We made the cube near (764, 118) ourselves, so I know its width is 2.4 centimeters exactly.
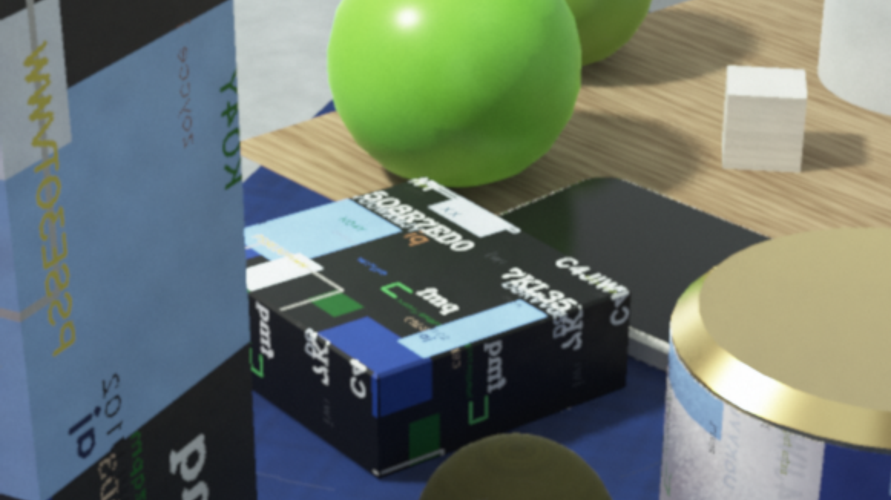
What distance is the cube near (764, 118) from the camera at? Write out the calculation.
True span ≈ 2.4 cm, as given
Edges: (725, 116), (804, 121)
Apparent span = √((804 - 725)² + (121 - 116)²) = 79 px
Focal length ≈ 2280 px
Depth = focal length · true span / apparent span = 2280 · 2.4 / 79 = 69.3 cm
